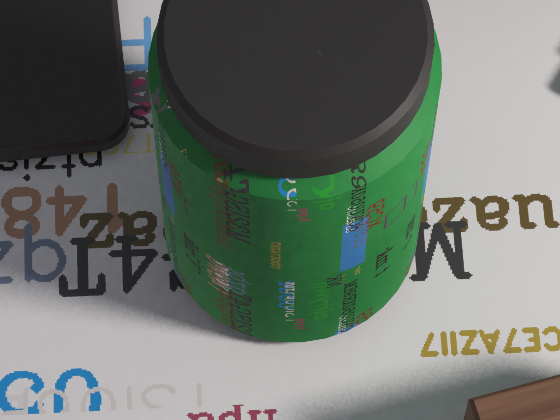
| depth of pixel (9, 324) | 0.71 metres |
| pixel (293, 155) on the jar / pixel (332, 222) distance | 0.04 metres |
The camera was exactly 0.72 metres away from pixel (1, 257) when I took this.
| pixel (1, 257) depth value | 0.72 metres |
